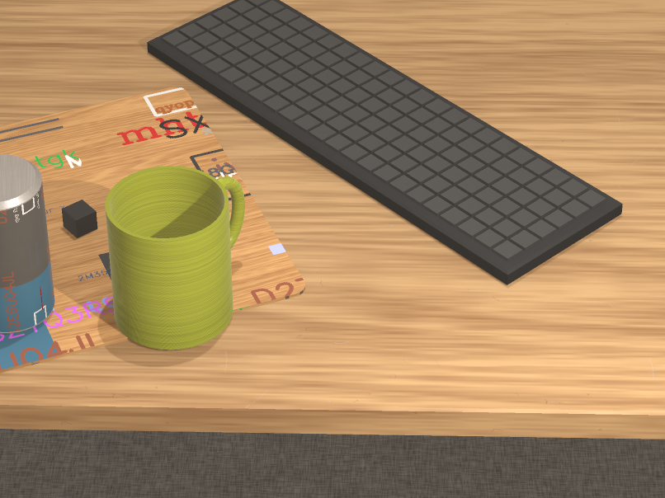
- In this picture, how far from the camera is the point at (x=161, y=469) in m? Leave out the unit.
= 2.86
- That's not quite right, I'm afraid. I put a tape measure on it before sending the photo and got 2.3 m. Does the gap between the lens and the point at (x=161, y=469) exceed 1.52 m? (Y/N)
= Y.
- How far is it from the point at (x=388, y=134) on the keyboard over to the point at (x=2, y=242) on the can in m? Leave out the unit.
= 0.3
